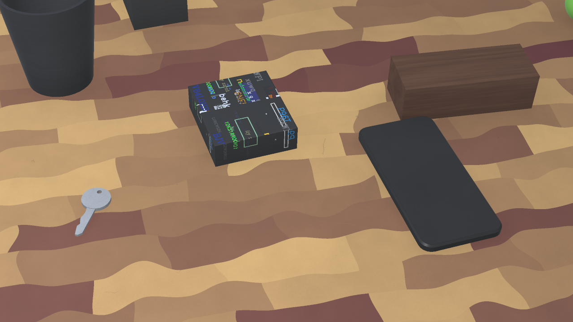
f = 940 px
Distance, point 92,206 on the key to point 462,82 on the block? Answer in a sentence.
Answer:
The vector from point 92,206 on the key to point 462,82 on the block has a length of 339 mm.
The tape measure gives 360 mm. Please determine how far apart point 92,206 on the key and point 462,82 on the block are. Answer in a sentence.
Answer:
The segment joining point 92,206 on the key and point 462,82 on the block has a length of 360 mm.
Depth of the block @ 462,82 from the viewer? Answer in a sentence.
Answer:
Along the camera's viewing axis, the block @ 462,82 is 885 mm out.
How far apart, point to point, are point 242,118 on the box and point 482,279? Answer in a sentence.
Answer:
The Euclidean distance from point 242,118 on the box to point 482,279 measures 260 mm.
